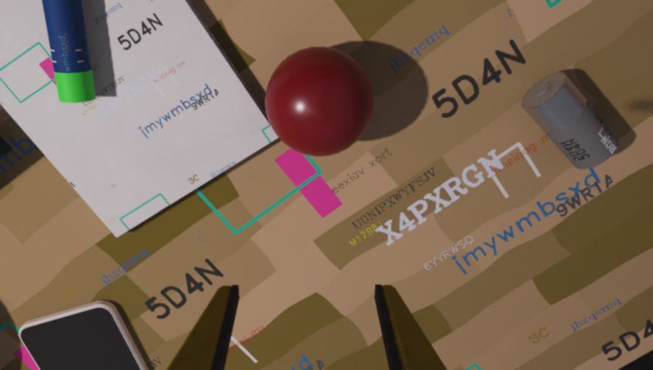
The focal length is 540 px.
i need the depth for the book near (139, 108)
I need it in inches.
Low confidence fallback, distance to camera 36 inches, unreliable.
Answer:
13.8 inches.
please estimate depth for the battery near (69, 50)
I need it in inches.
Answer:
12.5 inches.
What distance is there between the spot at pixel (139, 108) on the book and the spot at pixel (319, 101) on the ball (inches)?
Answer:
5 inches.
